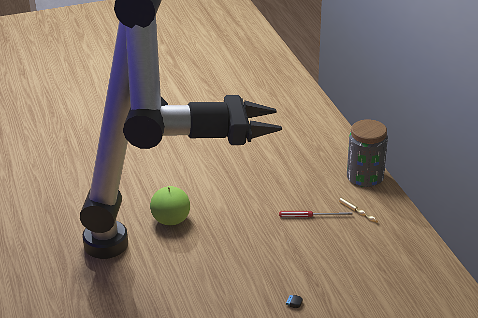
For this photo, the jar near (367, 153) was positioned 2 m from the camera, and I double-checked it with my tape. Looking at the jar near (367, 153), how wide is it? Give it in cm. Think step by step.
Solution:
Distance from the camera: about 200.0 cm (from the question)
Edges: (348, 151), (385, 155)
Size in the image = sqrt((385 - 348)^2 + (155 - 151)^2) = 37 px
Focal length: about 930 px
Real size = distance from the camera * size in the image / focal length = 200.0 * 37 / 930 = 8.0 cm
